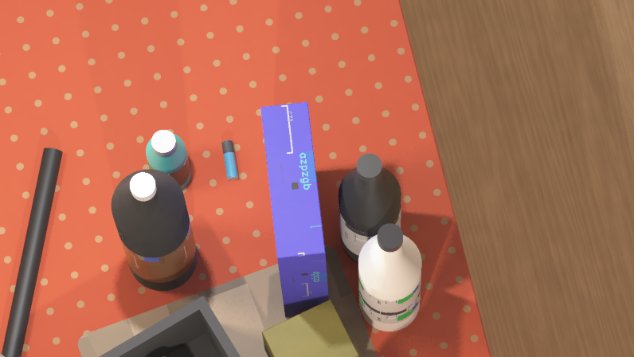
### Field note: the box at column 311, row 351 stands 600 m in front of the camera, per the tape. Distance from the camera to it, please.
Roughly 3.4 m. The 600 m figure must have the wrong number or unit.

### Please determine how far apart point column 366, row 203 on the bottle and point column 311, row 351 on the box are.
0.2 m.

